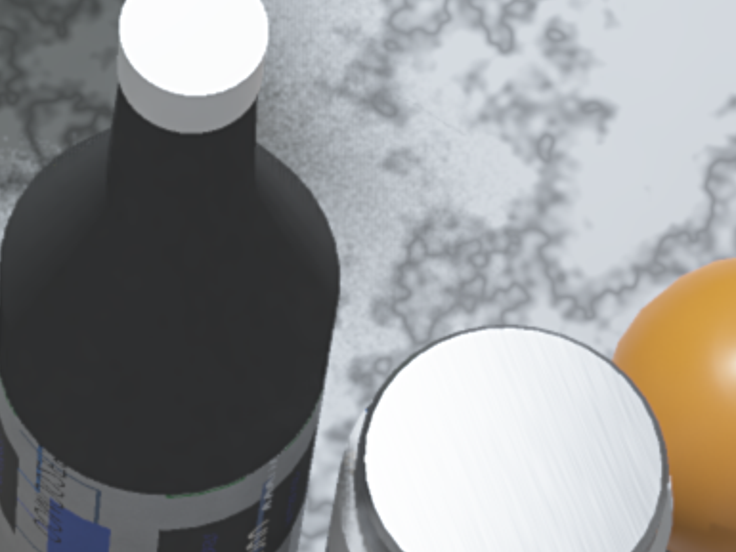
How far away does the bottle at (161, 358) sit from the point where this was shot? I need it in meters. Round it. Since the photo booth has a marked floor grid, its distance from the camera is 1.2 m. 1.2 m
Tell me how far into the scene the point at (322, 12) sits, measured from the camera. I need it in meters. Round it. 1.5 m
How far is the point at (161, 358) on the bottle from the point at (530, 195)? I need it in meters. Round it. 0.3 m
